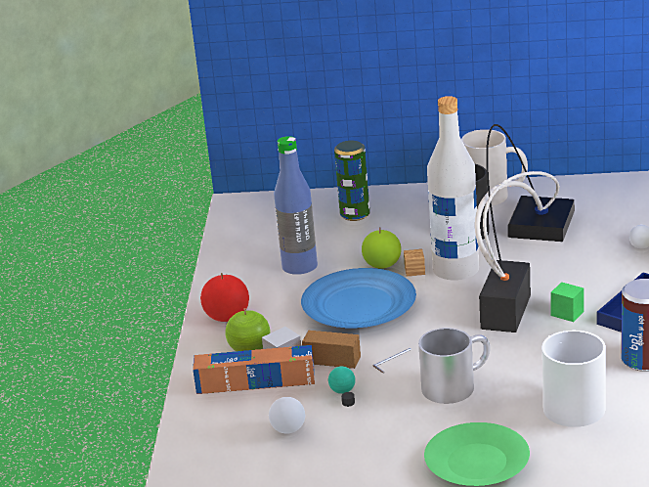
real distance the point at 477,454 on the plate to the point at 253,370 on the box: 0.4 metres
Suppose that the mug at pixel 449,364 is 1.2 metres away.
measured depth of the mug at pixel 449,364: 1.2 metres
